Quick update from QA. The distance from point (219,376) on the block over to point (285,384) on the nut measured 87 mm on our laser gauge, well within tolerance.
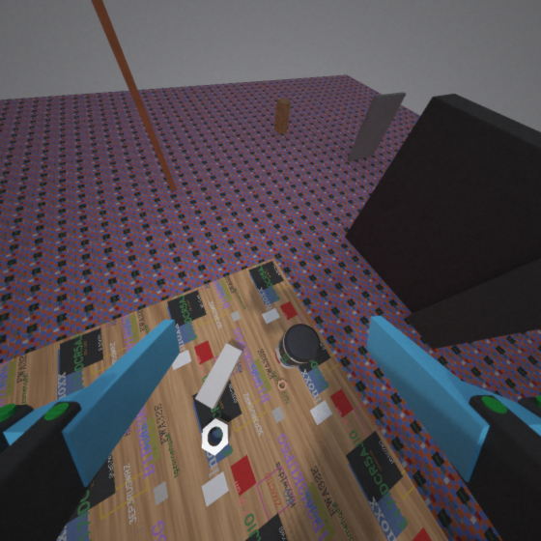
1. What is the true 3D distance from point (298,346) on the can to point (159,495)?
213 mm.
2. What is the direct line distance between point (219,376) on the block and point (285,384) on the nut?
87 mm.
